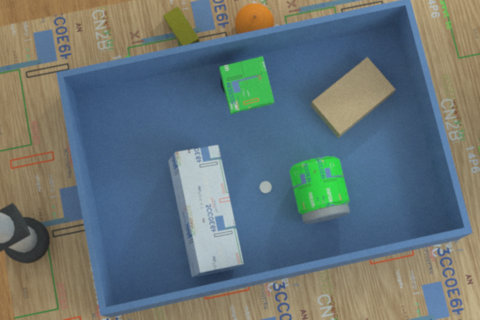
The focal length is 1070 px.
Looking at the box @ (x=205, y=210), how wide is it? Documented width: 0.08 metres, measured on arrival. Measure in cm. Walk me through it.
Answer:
Actual span: about 8.0 cm (as stated)
So the width is 8.0 cm.
